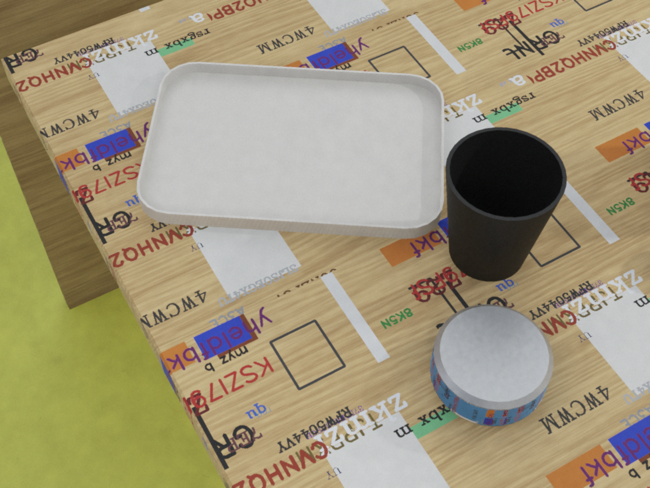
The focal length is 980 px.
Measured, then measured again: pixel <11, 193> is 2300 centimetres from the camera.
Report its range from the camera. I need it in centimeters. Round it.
About 178 centimetres, going by the photo. Is 2300 centimetres a typo?
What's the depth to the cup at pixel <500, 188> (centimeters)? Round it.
77 centimetres, roughly.
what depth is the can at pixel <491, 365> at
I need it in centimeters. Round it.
About 69 centimetres from the camera.
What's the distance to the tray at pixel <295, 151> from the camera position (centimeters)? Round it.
Roughly 84 centimetres.
